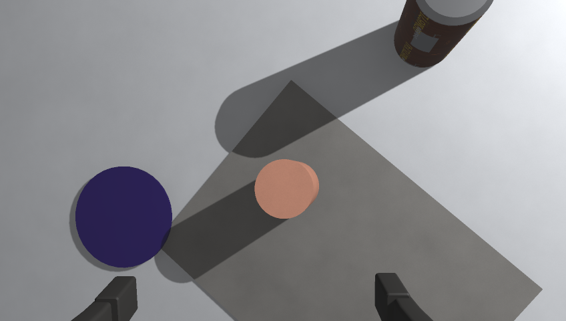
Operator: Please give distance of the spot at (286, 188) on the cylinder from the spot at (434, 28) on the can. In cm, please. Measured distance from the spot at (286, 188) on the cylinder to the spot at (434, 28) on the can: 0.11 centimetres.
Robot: Roughly 15.9 centimetres. The 0.11 centimetres figure must have the wrong number or unit.
